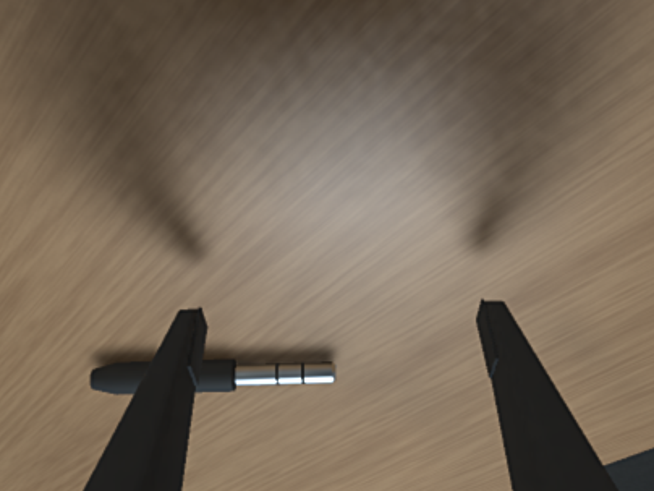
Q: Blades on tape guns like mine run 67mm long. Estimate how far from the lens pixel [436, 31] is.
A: The distance from the camera to pixel [436, 31] is 101mm.
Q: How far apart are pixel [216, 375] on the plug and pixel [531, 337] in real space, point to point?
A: The direct distance between pixel [216, 375] on the plug and pixel [531, 337] works out to 92mm.
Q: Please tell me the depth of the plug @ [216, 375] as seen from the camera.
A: The plug @ [216, 375] has a depth from the camera of 159mm.
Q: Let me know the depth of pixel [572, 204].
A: Measured from the camera, pixel [572, 204] is 127mm away.
